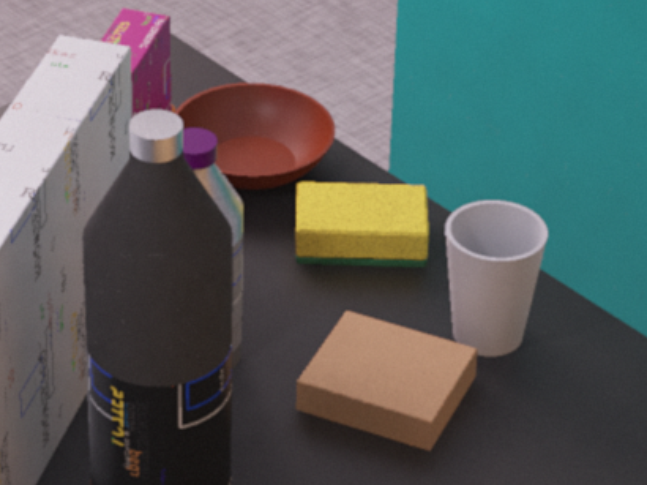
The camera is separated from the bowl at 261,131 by 1.94 metres.
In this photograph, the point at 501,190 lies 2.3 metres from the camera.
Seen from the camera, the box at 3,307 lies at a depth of 1.51 metres.
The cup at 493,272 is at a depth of 1.7 metres.
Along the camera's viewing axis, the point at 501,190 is 2.3 metres out.
